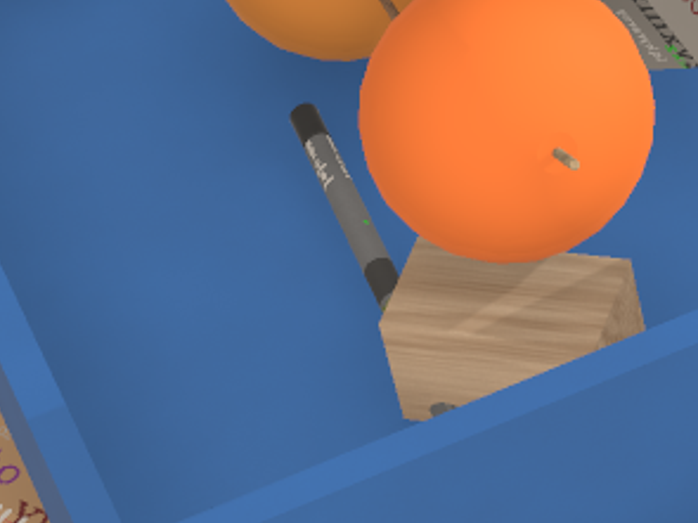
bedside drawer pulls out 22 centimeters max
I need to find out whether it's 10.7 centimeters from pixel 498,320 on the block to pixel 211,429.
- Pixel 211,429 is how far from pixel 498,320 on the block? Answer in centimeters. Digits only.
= 8.1
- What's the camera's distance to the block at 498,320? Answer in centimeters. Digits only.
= 106.1
